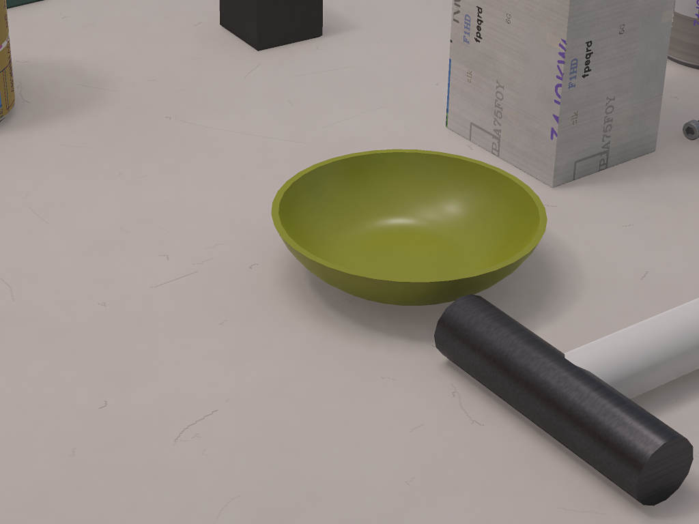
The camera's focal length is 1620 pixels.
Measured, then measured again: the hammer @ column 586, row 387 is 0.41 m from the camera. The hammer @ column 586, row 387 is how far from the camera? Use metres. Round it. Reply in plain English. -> The answer is 0.41 m.
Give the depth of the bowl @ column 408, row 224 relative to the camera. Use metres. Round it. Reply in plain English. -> That's 0.51 m.
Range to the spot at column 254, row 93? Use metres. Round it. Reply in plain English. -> 0.6 m from the camera.
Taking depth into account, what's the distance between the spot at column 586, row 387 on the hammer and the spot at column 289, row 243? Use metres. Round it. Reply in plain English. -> Straight line: 0.1 m.
